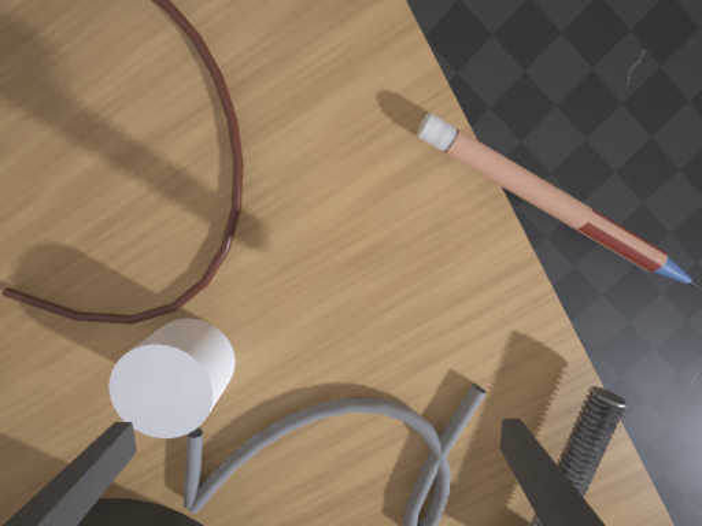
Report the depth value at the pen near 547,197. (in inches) 4.8 in
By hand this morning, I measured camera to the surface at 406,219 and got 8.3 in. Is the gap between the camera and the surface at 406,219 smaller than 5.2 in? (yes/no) No
